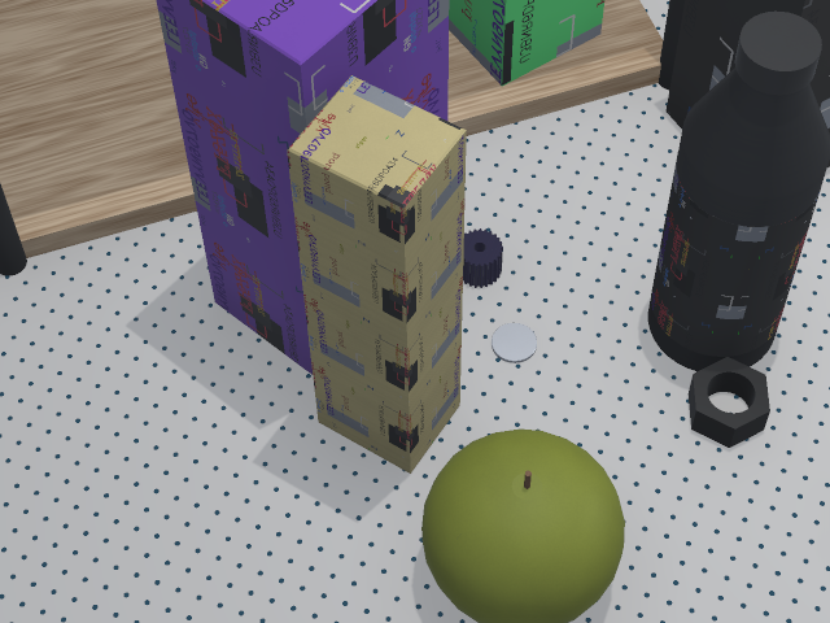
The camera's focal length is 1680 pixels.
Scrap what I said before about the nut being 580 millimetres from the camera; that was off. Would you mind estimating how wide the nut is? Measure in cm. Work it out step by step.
Depth ≈ 73.1 cm
Edges: (690, 384), (766, 419)
Span in the image = √((766 − 690)² + (419 − 384)²) = 84 px
Actual span = depth × span in the image / focal length = 73.1 × 84 / 1680 = 3.7 cm
